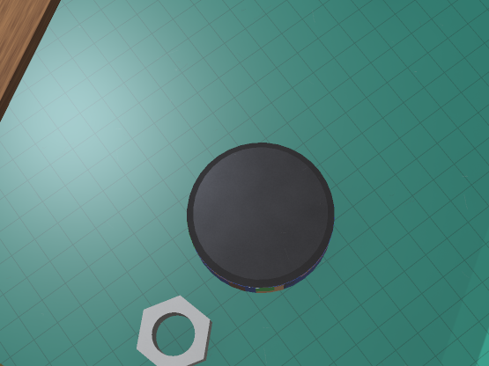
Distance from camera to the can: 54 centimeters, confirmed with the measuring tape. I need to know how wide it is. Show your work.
Depth: about 54.0 cm (your figure)
Endpoints: (187, 217), (334, 217)
Span in the image = 334 - 187 = 147 px
Focal length: about 950 px
Actual span = depth * span in the image / focal length = 54.0 * 147 / 950 = 8.4 cm
